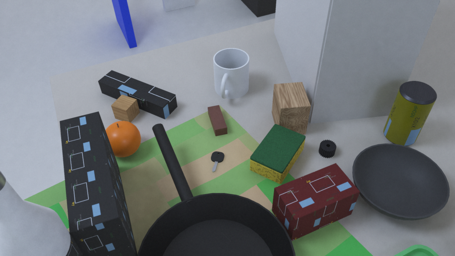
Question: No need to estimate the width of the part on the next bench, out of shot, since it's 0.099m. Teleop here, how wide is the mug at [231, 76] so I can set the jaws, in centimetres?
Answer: 7.7

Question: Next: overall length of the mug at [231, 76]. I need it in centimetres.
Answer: 11.7

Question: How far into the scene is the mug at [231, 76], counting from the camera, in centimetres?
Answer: 85.3

